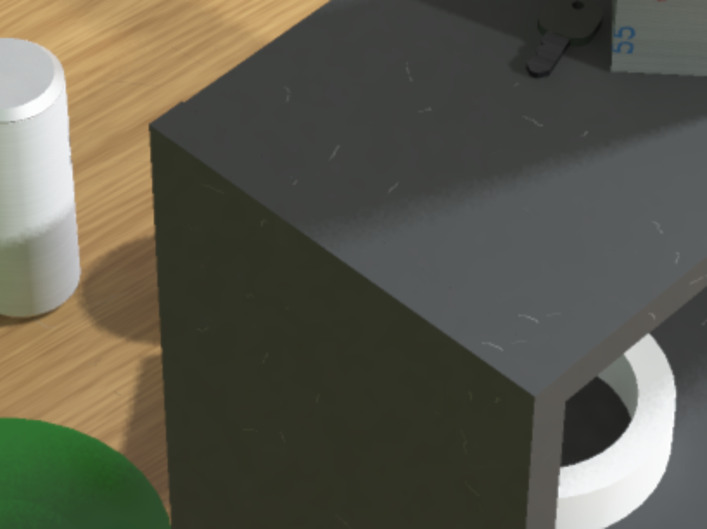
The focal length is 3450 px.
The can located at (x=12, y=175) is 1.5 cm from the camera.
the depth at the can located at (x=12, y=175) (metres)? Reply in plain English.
About 1.531 m, going by the photo. Is 1.5 cm a typo?

